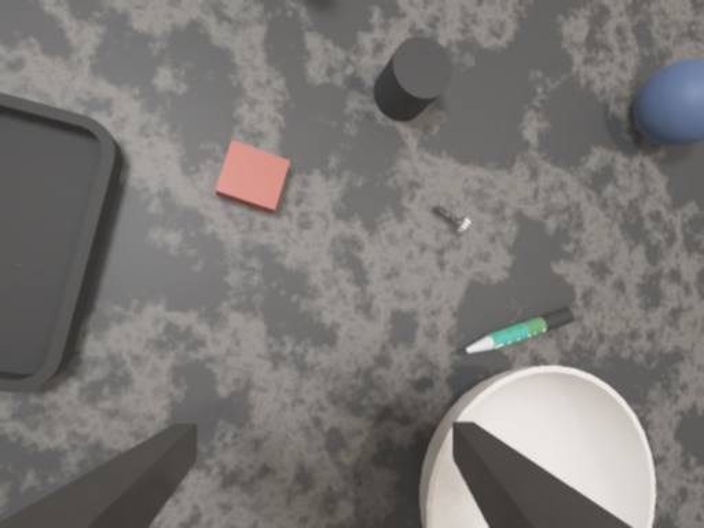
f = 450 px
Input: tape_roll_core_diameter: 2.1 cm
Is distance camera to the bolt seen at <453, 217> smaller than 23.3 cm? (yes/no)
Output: No
